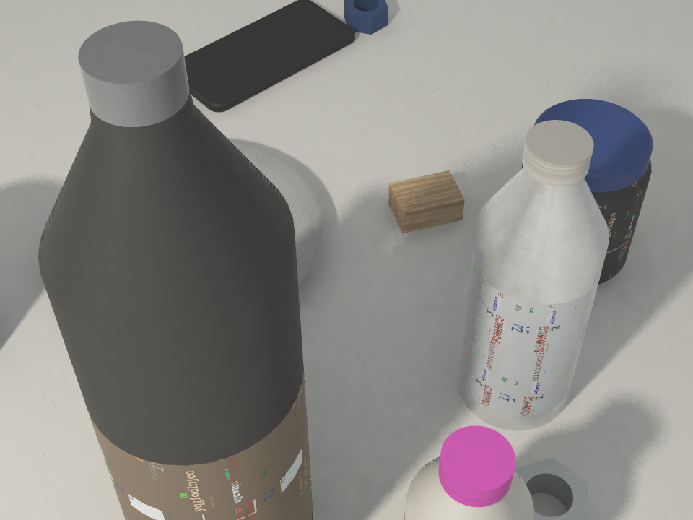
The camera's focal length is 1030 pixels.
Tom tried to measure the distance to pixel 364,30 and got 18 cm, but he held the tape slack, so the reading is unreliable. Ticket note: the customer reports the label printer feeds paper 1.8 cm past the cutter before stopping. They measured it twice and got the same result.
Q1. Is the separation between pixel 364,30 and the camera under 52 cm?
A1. No

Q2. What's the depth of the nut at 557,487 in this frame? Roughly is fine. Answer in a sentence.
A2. It's about 54 cm away.

